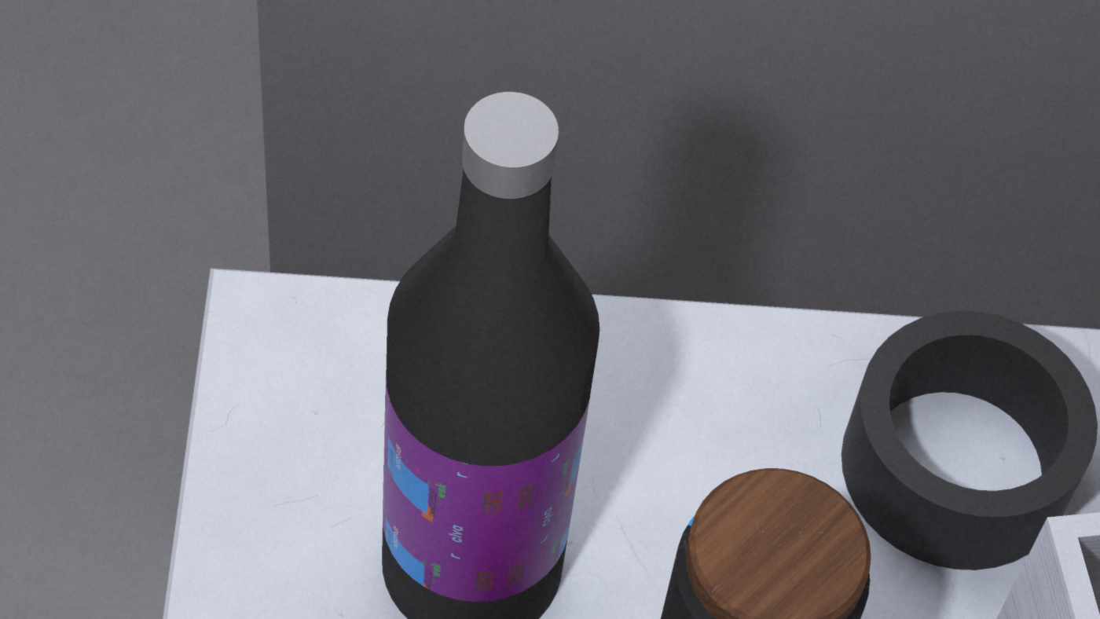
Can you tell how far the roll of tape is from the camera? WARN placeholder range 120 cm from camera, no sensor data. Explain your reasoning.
Physical size ≈ 9.8 cm
Edges: (860, 387), (1073, 493)
Size in pixels = √((1073 - 860)² + (493 - 387)²) = 238 px
Focal length ≈ 2460 px
Depth = focal length · physical size / size in pixels = 2460 · 9.8 / 238 = 101.3 cm
